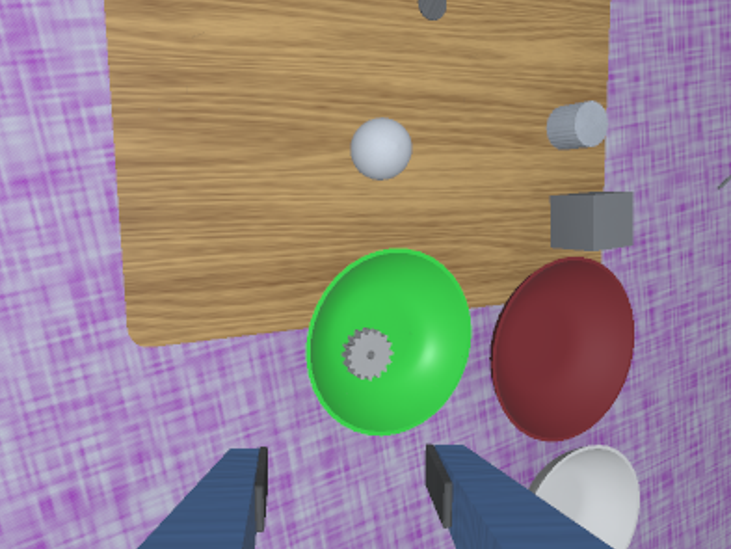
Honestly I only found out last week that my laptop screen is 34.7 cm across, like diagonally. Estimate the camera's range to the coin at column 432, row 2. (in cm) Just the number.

41.9

